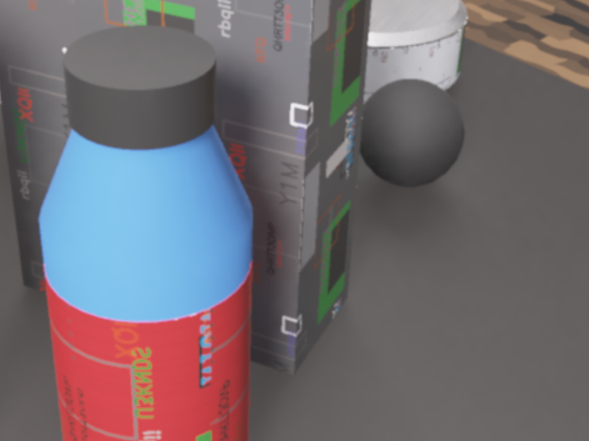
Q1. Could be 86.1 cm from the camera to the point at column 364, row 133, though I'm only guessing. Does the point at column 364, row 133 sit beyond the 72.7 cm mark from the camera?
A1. No

